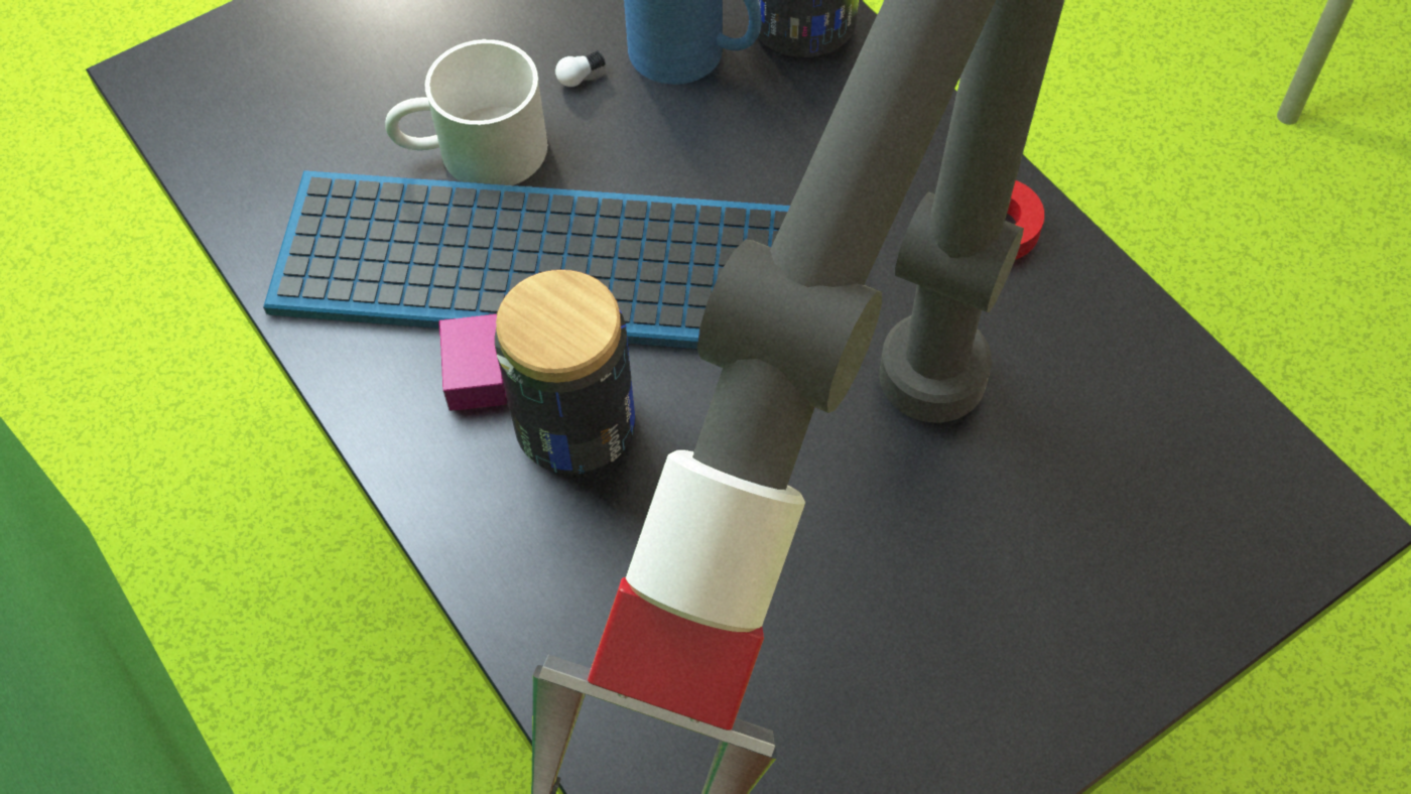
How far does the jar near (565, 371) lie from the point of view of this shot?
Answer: Around 0.98 m
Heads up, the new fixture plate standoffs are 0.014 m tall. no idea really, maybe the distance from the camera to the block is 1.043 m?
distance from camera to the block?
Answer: Around 1.108 m
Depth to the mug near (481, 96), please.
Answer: Around 1.252 m
